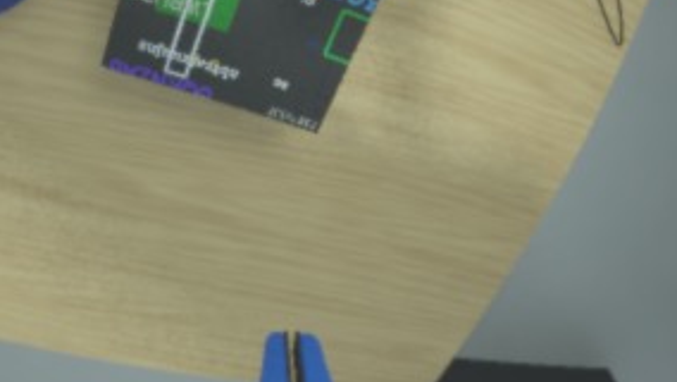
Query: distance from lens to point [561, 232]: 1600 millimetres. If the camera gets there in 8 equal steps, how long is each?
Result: That comes to 200 millimetres.
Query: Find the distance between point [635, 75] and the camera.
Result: It's 1359 millimetres away.
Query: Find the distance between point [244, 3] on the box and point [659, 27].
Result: Straight line: 1378 millimetres.
